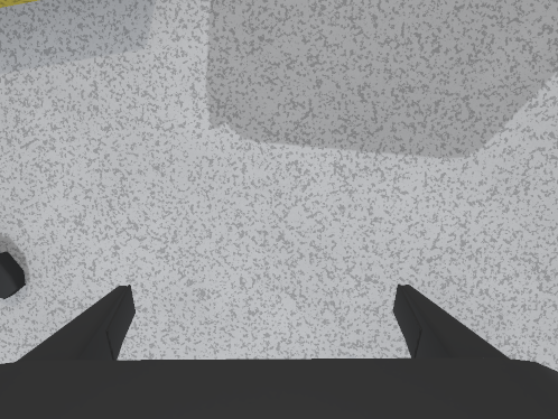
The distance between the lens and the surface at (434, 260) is 173 millimeters.
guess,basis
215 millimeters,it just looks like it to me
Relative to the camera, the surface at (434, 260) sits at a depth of 173 millimeters.
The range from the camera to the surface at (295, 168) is 170 millimeters.
